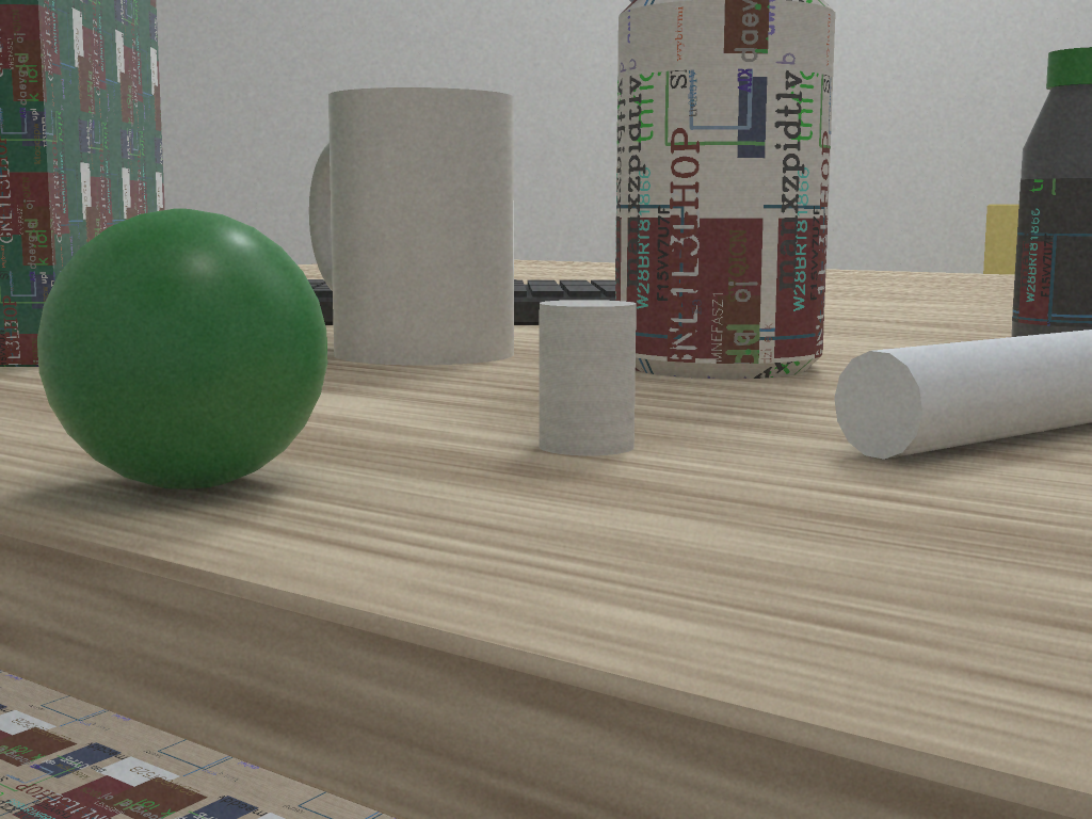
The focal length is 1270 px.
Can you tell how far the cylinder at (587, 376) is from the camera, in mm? 294 mm.
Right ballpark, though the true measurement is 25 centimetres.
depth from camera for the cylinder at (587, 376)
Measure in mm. 250 mm.
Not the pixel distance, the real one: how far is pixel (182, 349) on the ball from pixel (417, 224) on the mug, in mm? 205 mm.
